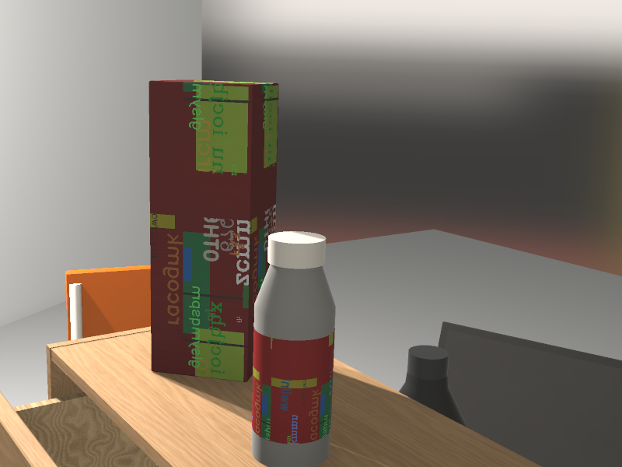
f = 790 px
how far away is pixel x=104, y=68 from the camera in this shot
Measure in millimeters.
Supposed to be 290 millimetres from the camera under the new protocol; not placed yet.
~4602 millimetres
